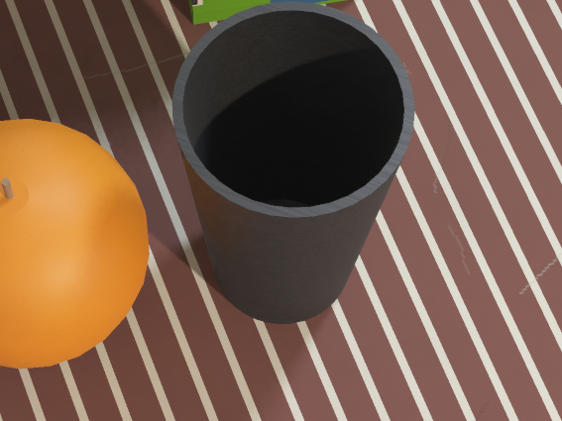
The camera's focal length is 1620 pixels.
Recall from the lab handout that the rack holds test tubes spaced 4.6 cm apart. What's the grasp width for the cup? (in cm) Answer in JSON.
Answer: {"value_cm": 6.6}
